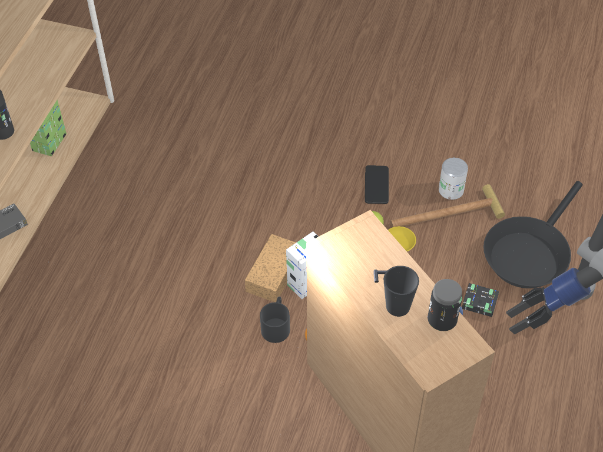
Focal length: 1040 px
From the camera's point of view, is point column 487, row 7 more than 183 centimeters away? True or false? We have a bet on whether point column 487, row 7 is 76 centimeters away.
True

